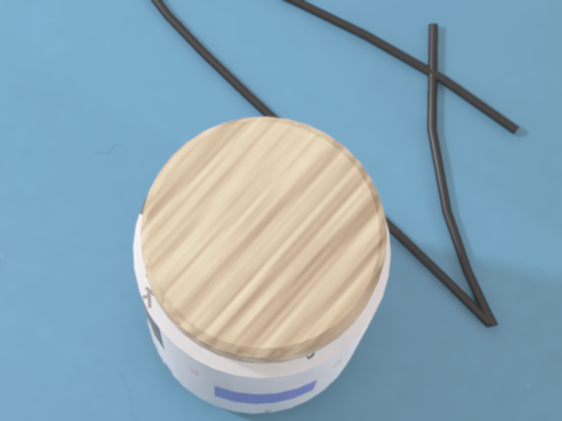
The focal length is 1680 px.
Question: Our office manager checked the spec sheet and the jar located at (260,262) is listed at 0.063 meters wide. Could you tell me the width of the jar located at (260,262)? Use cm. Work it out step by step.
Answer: Physical size ≈ 6.3 cm (from the question)
There's nothing to calculate: the width is 6.3 cm.
